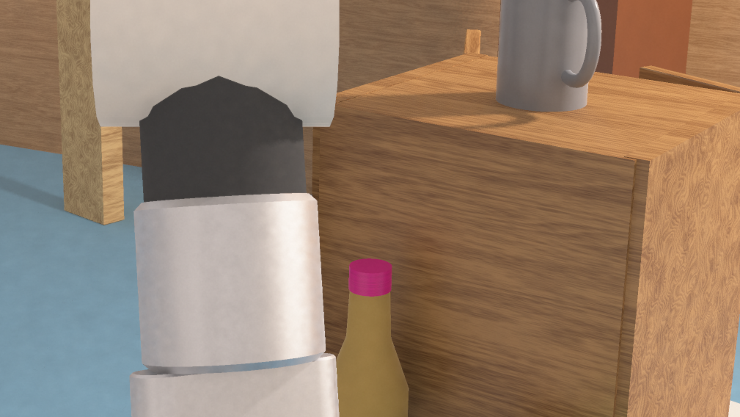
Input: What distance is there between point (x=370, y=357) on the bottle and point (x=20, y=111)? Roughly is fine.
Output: around 406 cm
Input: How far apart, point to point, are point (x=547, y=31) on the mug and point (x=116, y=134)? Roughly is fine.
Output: around 316 cm
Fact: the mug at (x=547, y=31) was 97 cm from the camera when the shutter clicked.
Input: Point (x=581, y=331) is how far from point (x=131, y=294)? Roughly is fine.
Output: around 271 cm
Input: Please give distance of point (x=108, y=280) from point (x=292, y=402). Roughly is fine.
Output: around 316 cm
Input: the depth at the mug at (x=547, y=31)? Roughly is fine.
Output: 97 cm
